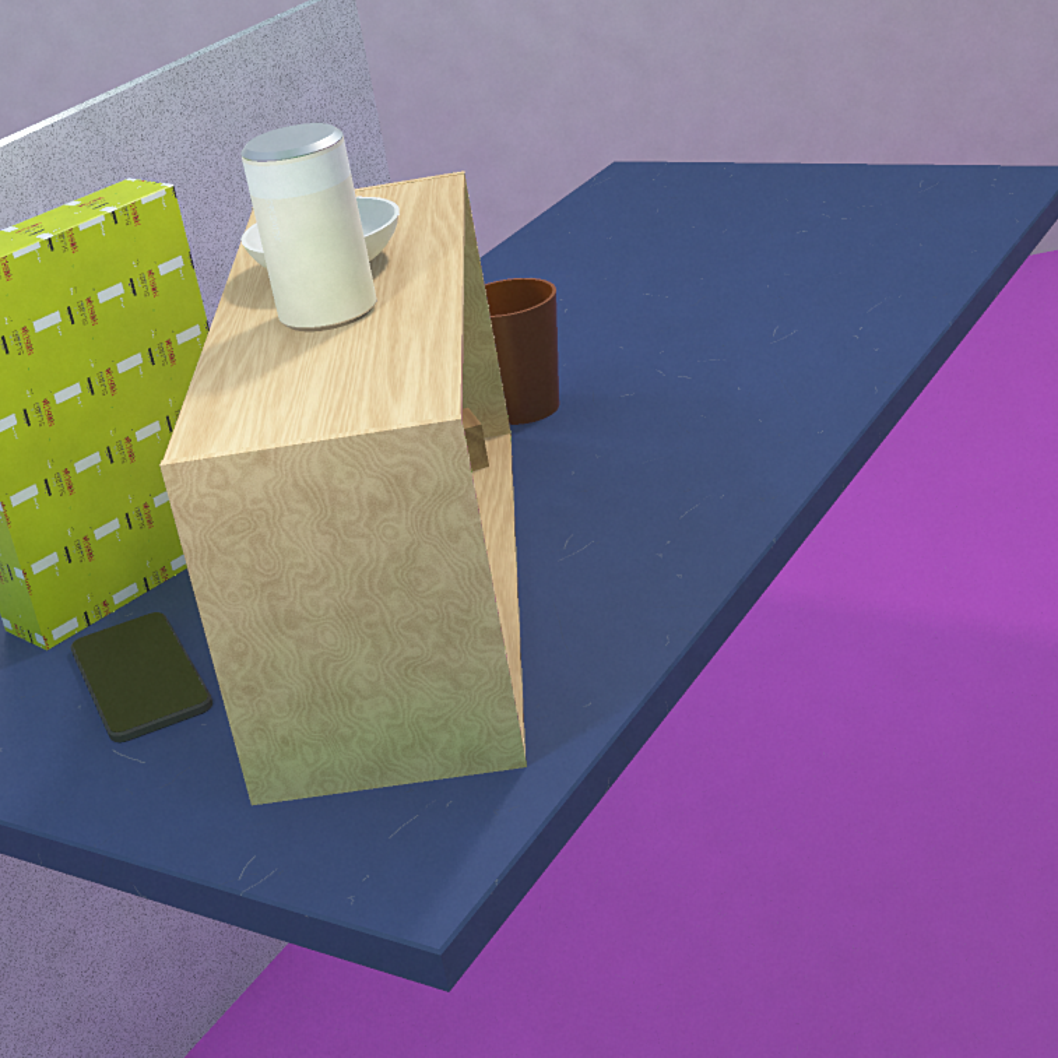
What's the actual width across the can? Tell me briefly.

Close to 6.5 cm.

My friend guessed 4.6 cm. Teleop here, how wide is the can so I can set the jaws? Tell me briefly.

6.5 cm

